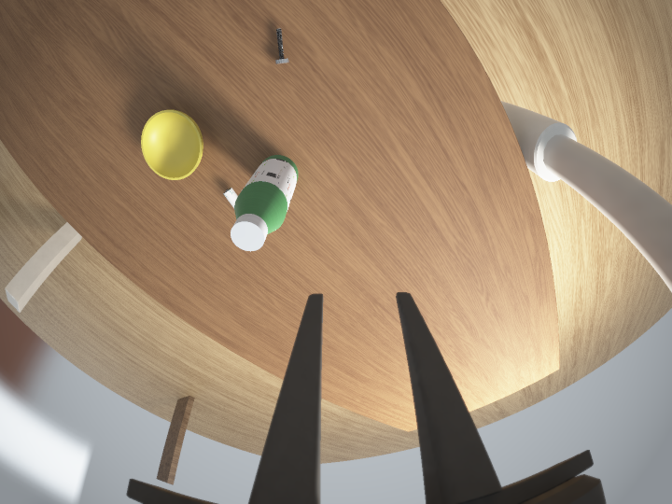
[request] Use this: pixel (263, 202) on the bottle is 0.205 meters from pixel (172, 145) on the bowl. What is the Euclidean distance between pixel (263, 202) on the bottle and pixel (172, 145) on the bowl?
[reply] 0.205 meters
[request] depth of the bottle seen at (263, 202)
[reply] 0.253 meters
